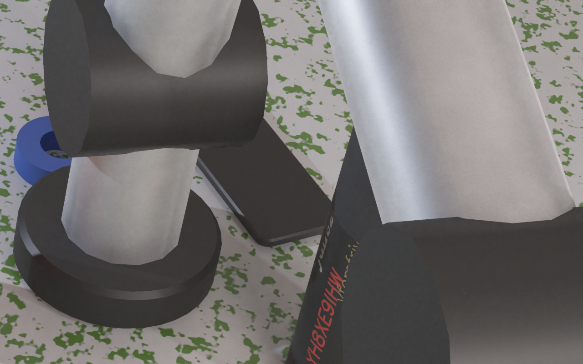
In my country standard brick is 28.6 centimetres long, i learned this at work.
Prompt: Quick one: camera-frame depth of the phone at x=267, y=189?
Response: 156.1 centimetres

